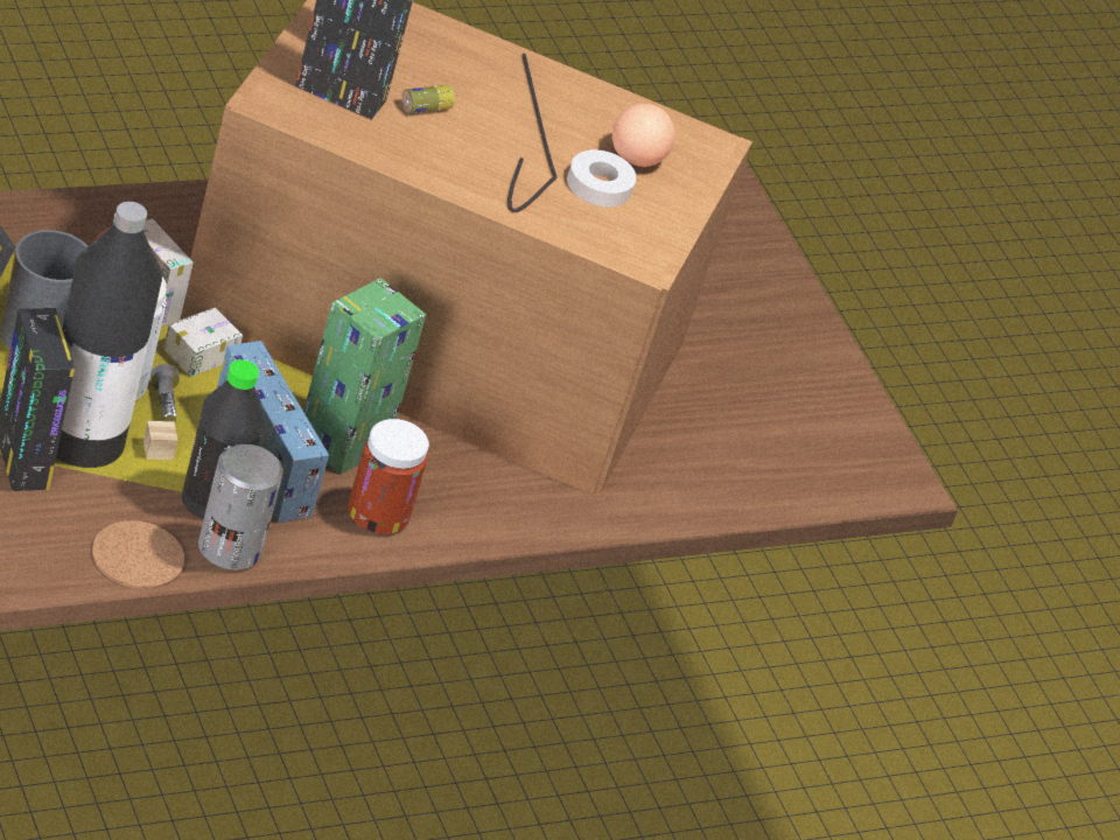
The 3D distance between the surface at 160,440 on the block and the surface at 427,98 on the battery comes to 0.46 m.
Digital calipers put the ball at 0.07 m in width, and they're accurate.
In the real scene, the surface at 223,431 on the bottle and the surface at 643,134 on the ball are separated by 0.61 m, point to point.
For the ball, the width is 0.07 m.
